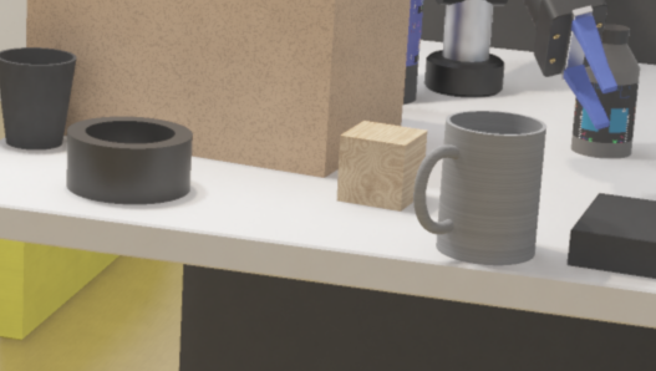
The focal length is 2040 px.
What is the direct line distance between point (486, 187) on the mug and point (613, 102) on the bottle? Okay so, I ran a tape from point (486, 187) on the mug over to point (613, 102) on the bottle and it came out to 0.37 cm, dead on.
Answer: That 0.37 cm doesn't fit this picture. I'd estimate 0.37m.
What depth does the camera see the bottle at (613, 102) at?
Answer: 1.89m
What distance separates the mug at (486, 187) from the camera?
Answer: 1.56m
